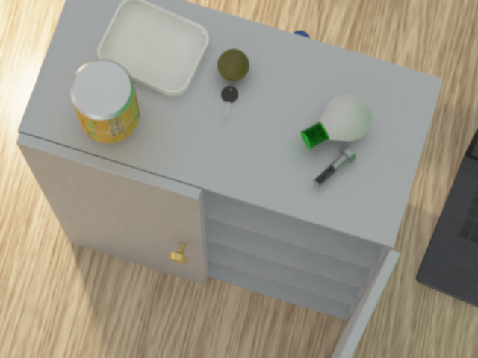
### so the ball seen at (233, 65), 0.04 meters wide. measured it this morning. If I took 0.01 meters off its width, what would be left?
It works out to 0.03 meters.

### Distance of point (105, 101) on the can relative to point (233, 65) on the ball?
I get 0.19 meters.

